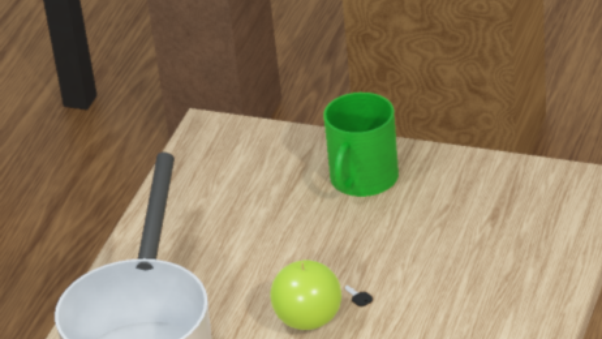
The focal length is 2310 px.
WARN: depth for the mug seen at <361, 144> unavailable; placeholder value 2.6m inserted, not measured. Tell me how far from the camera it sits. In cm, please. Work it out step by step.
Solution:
Real size: about 8.4 cm
Edges: (327, 147), (395, 142)
Apparent size = sqrt((395 - 327)^2 + (147 - 142)^2) = 68 px
Distance = focal length * real size / apparent size = 2310 * 8.4 / 68 = 285.4 cm
